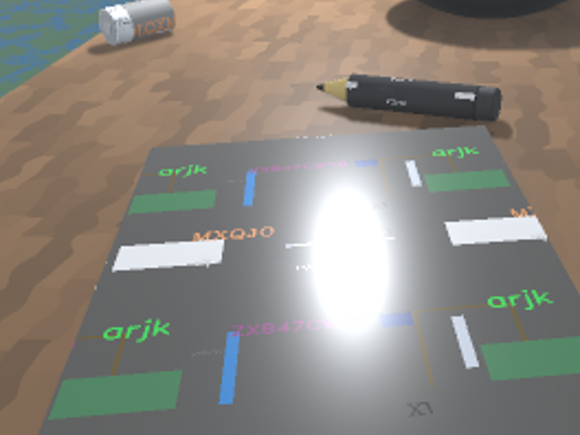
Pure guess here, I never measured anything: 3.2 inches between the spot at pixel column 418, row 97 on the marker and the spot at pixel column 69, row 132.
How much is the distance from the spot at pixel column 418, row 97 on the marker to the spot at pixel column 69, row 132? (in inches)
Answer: 7.7 inches
